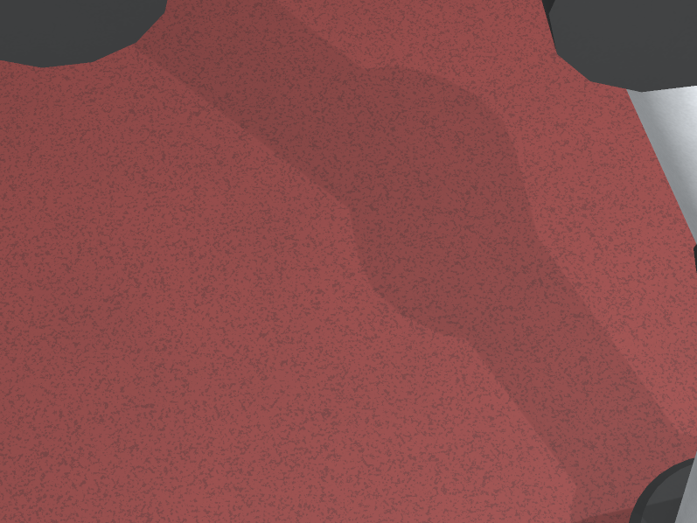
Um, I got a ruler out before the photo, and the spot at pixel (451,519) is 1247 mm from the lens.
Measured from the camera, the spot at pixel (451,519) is 1247 mm away.
